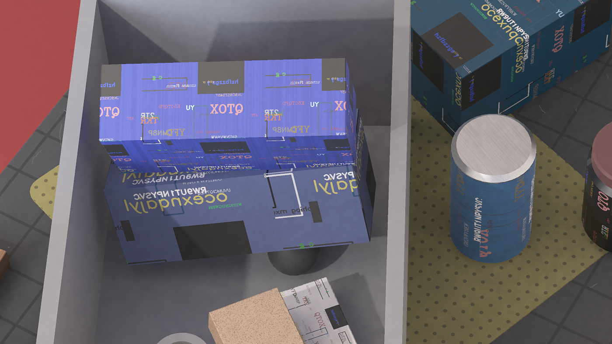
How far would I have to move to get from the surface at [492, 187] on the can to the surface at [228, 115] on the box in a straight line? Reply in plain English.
The direct distance between the surface at [492, 187] on the can and the surface at [228, 115] on the box works out to 0.7 feet.

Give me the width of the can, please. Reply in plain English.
The physical width of the can comes out to 0.2 feet.

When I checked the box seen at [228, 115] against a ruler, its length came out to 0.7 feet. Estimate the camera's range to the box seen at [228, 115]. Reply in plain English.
The camera is separated from the box seen at [228, 115] by 6.1 feet.

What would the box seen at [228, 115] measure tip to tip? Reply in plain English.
The span of the box seen at [228, 115] along its longest direction is 0.7 feet.

